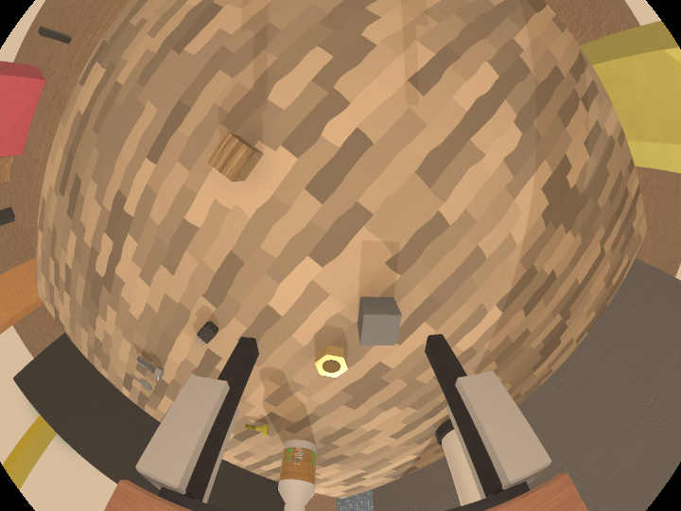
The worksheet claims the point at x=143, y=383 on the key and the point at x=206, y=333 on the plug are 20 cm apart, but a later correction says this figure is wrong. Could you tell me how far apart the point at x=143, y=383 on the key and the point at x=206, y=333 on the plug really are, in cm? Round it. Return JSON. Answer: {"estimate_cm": 24}
